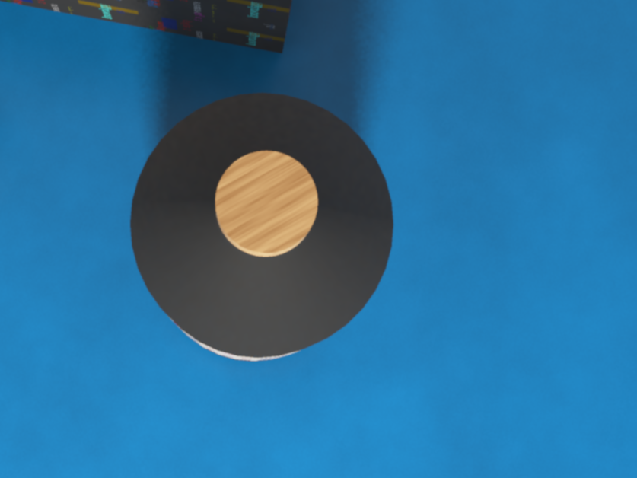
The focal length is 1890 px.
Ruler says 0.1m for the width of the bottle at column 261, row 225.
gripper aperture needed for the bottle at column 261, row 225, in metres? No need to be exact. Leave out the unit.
0.1
